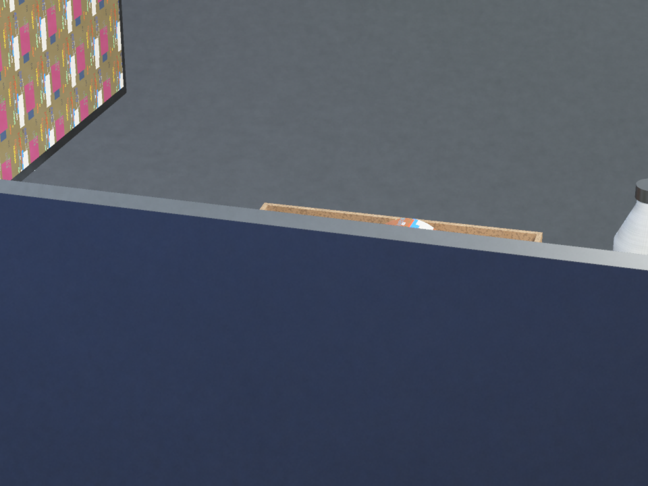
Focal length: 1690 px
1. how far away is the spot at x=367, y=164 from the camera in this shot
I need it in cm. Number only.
448.3
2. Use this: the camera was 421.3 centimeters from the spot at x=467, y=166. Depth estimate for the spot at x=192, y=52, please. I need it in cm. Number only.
499.3
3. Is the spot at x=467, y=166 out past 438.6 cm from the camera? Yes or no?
no
